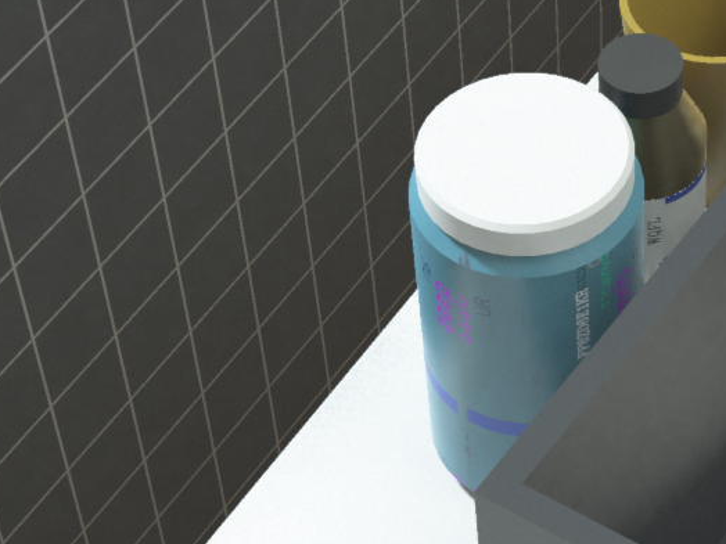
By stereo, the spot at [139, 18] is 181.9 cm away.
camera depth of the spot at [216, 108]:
195.5 cm
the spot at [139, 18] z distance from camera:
181.9 cm
